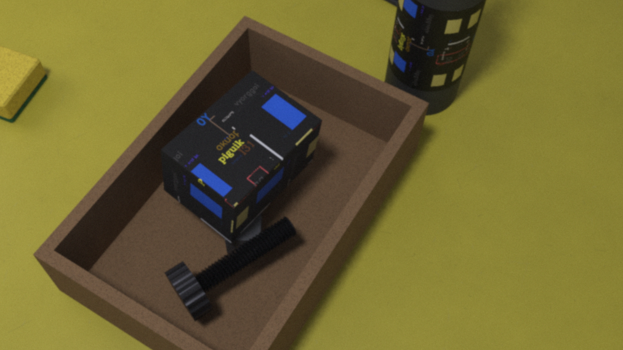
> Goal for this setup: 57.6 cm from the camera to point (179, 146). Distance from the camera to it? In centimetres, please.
~58.5 cm.
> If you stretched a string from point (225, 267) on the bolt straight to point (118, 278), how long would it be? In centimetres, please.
~10.6 cm.
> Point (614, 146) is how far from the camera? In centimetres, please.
~72.4 cm.
